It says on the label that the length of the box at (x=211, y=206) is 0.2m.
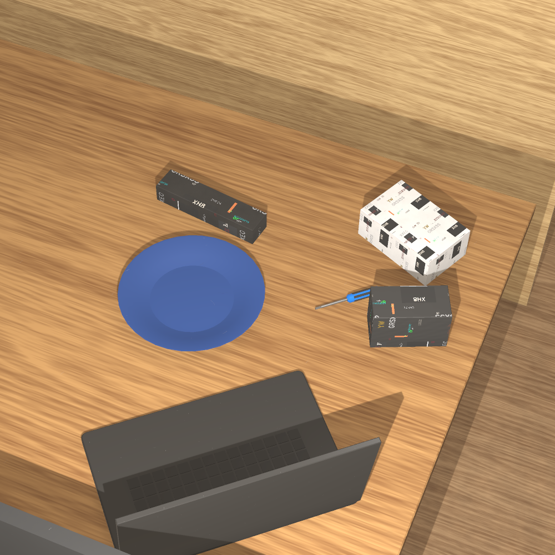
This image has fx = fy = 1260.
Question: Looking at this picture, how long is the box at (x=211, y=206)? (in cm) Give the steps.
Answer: Real size: about 20.0 cm (your figure)
Answer: 20.0 cm
